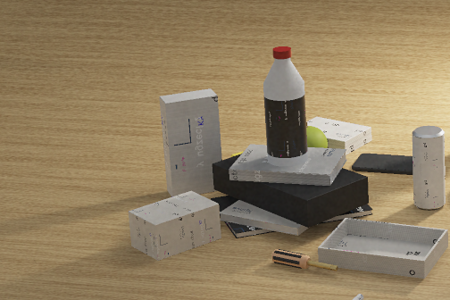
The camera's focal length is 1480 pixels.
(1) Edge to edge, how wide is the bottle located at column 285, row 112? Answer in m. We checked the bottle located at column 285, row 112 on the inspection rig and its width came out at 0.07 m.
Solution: 0.07
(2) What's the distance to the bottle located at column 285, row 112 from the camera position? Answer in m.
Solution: 2.57
